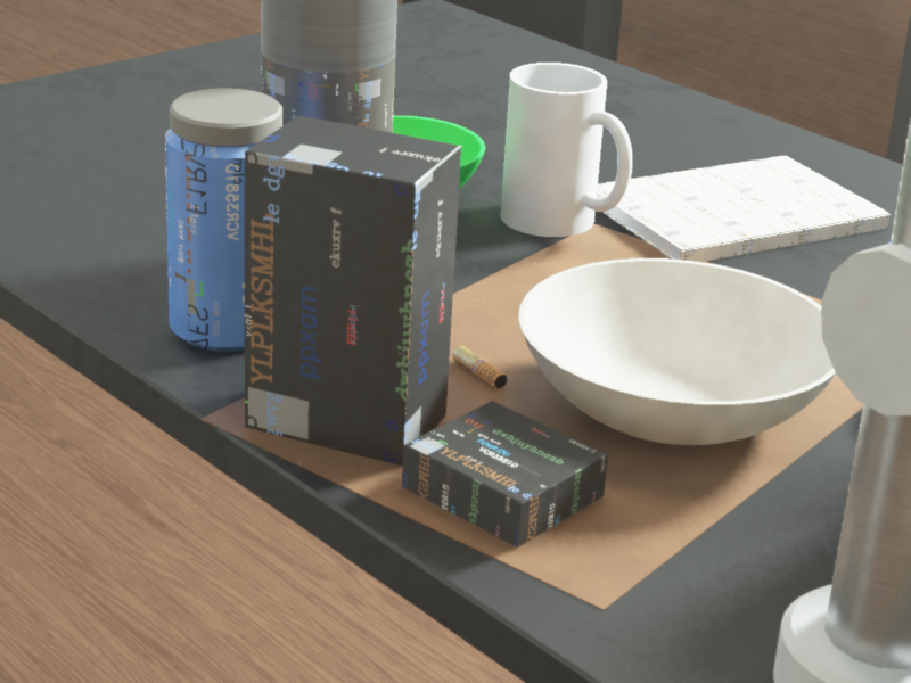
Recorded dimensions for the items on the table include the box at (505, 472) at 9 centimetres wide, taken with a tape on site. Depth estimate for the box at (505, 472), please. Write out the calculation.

True size = 9.0 cm, as given
Opposite edges: (423, 435), (581, 509)
Apparent size = √((581 - 423)² + (509 - 435)²) = 174 px
Focal length ≈ 1780 px
Depth = focal length × true size / apparent size = 1780 × 9.0 / 174 = 92.1 cm
